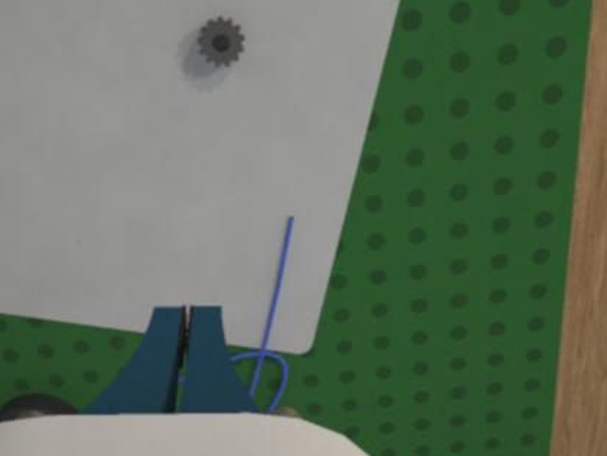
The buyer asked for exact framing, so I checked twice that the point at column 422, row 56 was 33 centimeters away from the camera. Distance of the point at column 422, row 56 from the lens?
The z-distance from the camera to the point at column 422, row 56 is 33 centimeters.

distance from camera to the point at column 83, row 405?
The scene depth at the point at column 83, row 405 is 40.5 centimeters.

